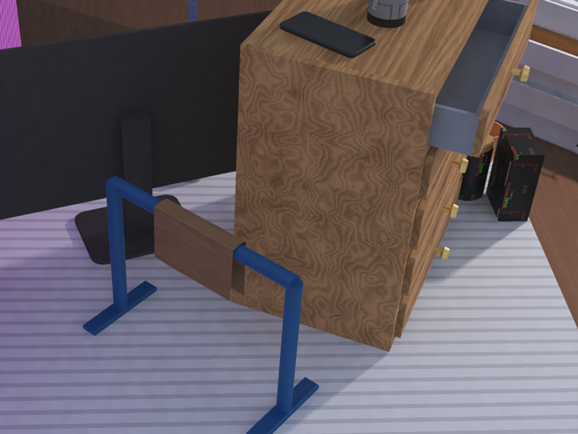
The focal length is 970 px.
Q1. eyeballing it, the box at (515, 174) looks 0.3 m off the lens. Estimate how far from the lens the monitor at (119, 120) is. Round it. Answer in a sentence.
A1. I'd say 1.8 m.

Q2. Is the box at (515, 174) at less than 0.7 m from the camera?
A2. nope

